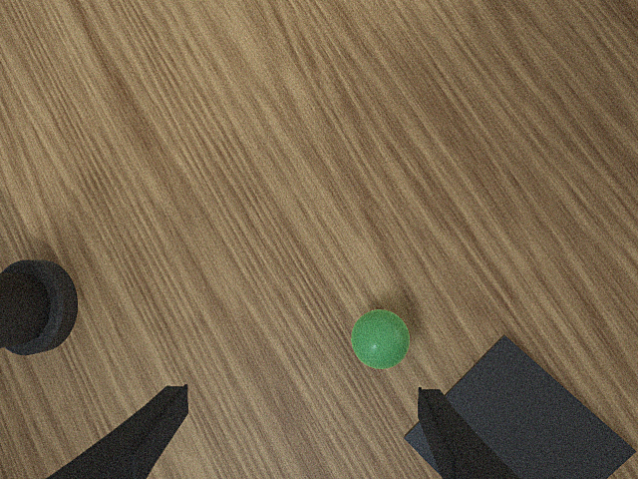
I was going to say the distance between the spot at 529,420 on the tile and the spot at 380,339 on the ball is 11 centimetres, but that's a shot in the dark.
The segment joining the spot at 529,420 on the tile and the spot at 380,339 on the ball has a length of 12.1 centimetres.
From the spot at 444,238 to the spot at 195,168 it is 22.5 centimetres.
